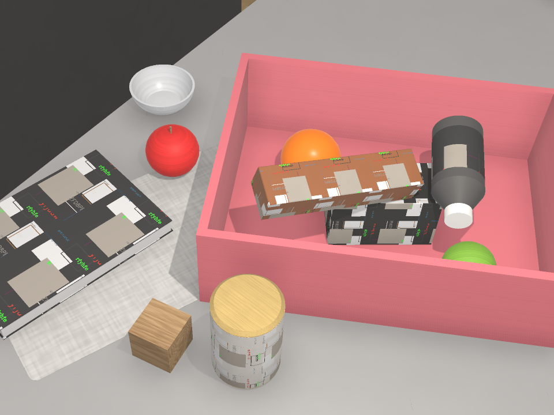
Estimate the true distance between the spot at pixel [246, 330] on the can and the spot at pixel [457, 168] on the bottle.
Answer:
~29.9 cm.
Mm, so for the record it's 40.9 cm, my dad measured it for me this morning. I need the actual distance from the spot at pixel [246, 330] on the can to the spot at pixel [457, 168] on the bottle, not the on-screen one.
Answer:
40.9 cm.
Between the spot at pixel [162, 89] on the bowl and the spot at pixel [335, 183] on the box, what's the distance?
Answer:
~52.5 cm.
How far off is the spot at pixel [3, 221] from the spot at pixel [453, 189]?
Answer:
~71.3 cm.
